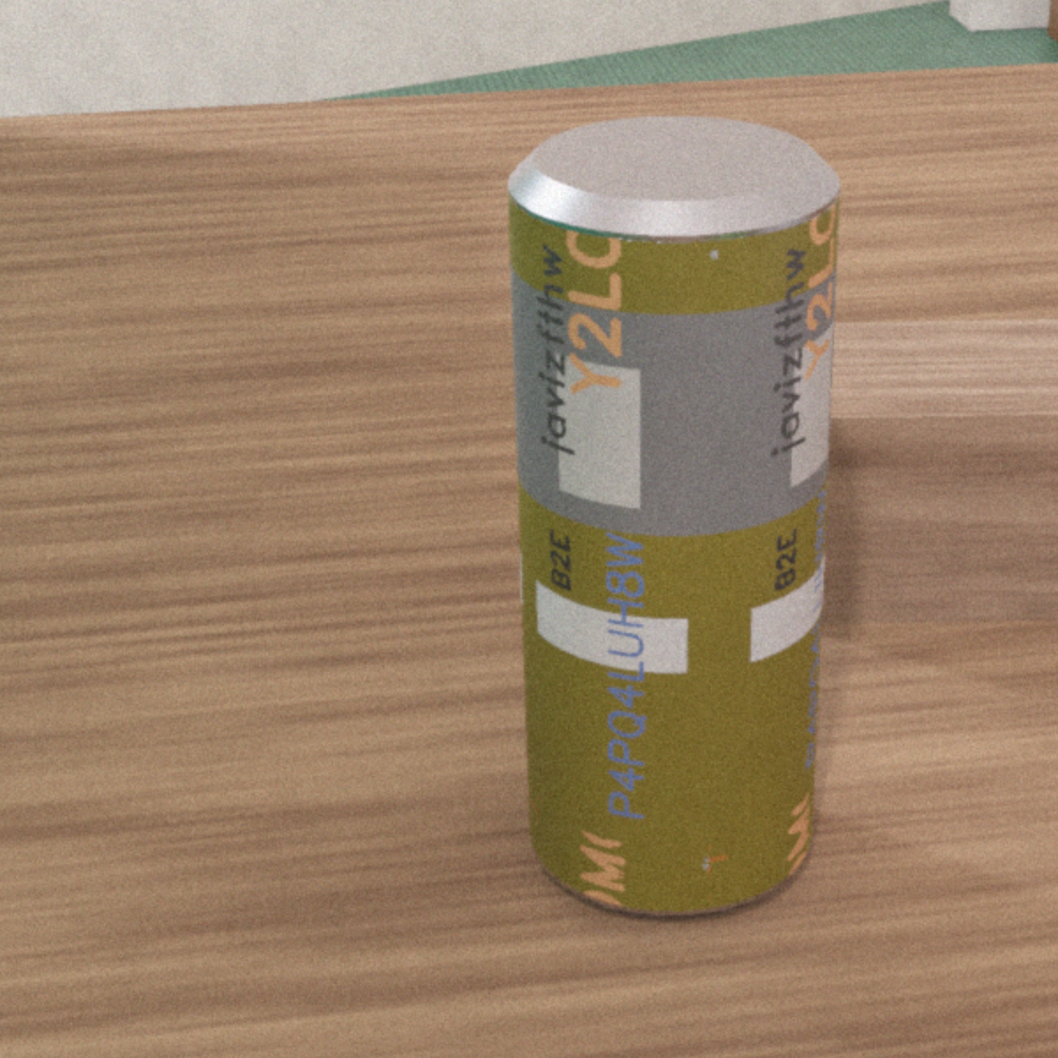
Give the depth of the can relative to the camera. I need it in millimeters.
339
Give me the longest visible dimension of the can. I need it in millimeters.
139
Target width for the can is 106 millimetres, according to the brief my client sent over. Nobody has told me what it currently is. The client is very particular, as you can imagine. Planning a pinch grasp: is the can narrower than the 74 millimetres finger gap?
Yep.
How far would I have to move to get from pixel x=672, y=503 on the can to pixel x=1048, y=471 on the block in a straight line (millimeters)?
148
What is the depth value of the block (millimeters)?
461
